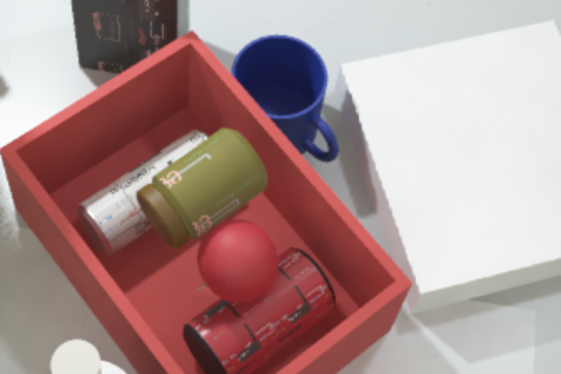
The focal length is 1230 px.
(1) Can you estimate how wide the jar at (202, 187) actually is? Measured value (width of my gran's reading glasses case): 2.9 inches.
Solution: 2.4 inches
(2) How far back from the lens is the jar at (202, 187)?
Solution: 39.4 inches
